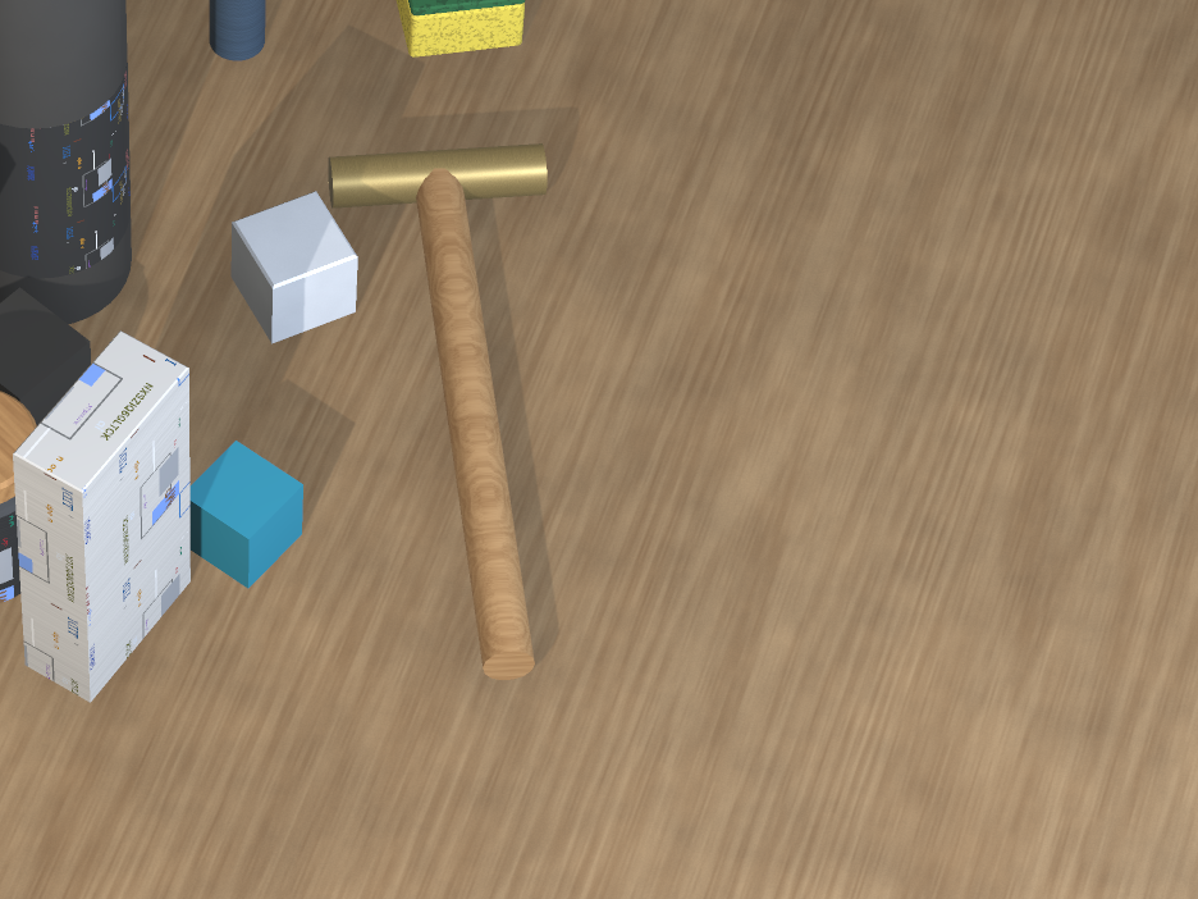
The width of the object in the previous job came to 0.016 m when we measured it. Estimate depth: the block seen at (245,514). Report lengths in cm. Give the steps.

Actual size ~ 5.7 cm
Endpoints: (194, 482), (289, 545)
Size in the image = sqrt((289 - 194)**2 + (545 - 482)**2) = 114 px
Focal length ~ 4550 px
Depth = focal length * actual size / size in the image = 4550 * 5.7 / 114 = 227.5 cm
